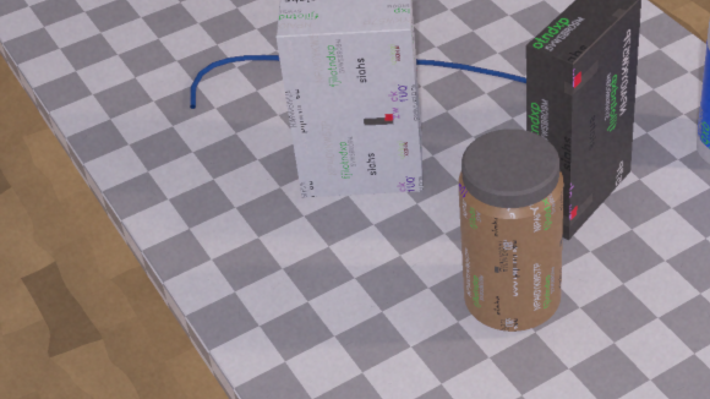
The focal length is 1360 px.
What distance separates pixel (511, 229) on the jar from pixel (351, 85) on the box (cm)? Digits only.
18.3
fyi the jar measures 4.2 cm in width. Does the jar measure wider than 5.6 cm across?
No.
